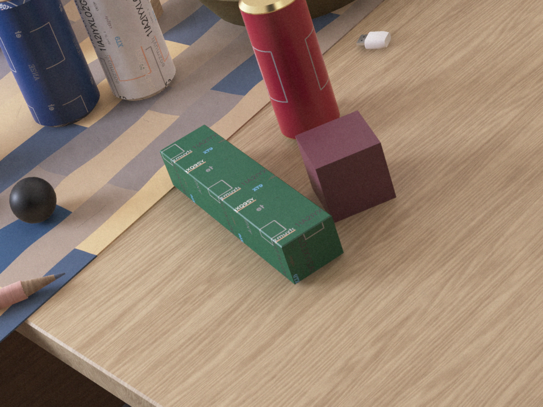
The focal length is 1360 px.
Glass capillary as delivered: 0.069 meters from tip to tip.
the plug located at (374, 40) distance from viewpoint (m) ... 1.236
